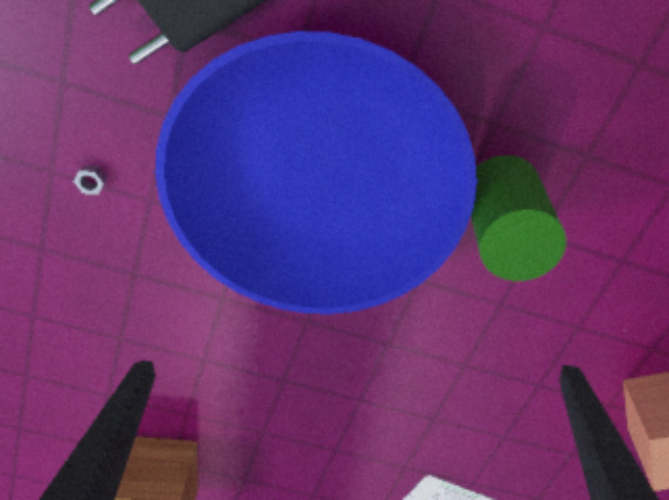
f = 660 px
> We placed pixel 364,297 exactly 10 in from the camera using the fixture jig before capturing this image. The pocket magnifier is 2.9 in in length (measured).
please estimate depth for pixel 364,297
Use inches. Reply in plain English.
Along the camera's viewing axis, pixel 364,297 is 10 in out.
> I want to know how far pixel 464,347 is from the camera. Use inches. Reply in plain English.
Along the camera's viewing axis, pixel 464,347 is 11.7 in out.
